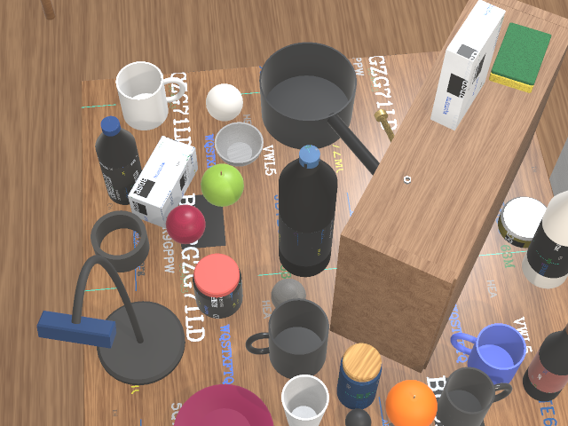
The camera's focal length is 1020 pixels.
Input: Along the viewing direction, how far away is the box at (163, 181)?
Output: I'd estimate 171 cm.
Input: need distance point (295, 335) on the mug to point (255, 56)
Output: About 121 cm apart.
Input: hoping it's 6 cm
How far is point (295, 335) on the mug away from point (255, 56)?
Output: I get 121 cm.
